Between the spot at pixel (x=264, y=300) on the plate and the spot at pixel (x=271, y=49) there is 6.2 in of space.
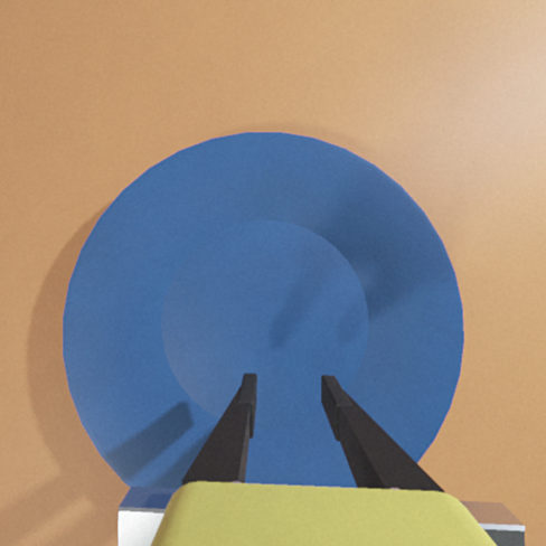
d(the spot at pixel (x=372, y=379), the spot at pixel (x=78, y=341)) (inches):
6.5
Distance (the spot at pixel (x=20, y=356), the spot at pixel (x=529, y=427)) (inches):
12.3
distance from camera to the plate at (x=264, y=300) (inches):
5.8
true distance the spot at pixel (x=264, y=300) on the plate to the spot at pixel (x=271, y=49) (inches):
6.2
